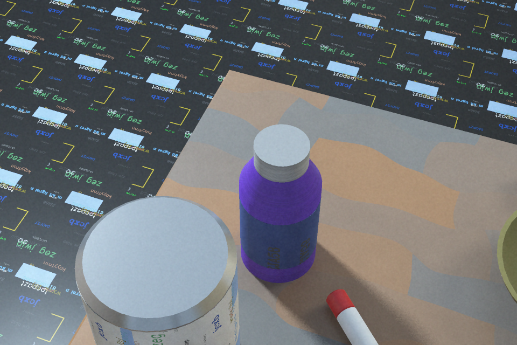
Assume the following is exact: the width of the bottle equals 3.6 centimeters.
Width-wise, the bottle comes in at 3.6 centimeters.
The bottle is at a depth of 34.9 centimeters.
